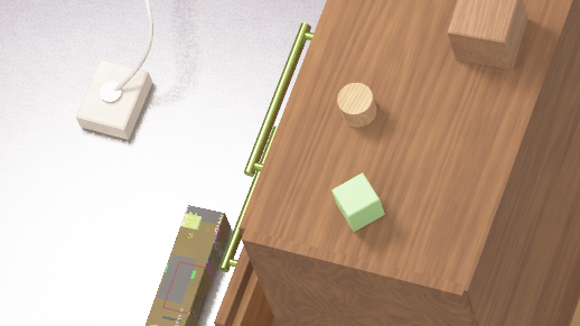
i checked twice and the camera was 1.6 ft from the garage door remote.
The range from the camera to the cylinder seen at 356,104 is 13.1 ft.
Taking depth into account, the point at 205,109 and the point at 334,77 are 1.6 ft apart.
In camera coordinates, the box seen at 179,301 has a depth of 14.4 ft.
